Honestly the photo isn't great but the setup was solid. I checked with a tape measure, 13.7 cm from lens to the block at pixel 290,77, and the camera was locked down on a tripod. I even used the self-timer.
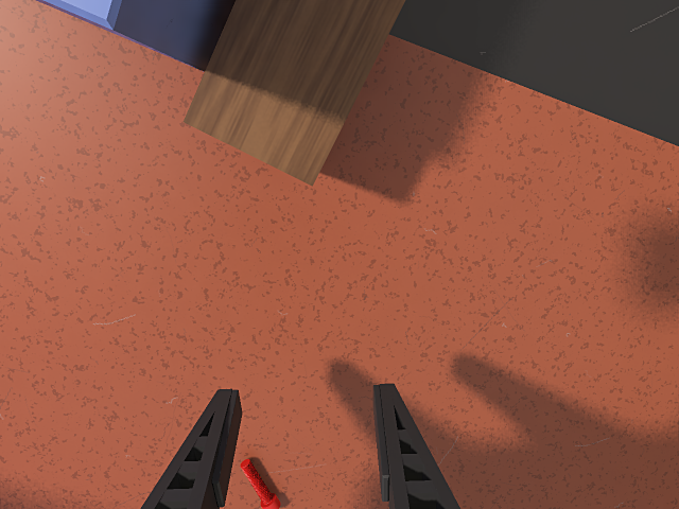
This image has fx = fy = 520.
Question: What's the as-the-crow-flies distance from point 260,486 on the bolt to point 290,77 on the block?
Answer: Straight line: 16.6 cm.

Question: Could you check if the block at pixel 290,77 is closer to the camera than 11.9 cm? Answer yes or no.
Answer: No.

